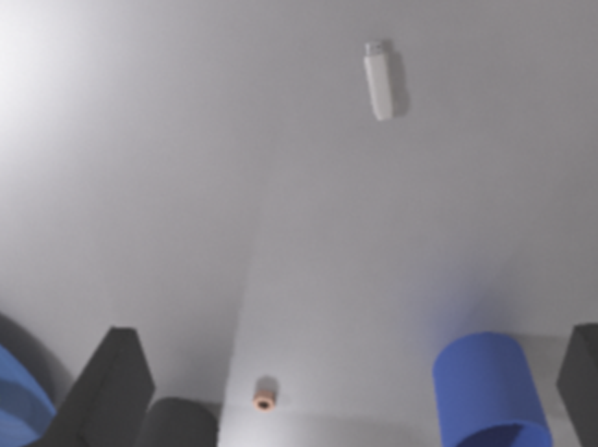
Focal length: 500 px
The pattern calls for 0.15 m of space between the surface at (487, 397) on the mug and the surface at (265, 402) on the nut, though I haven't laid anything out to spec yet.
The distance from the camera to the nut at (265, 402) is 0.375 m.
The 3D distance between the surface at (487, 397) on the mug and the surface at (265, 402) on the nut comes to 0.178 m.
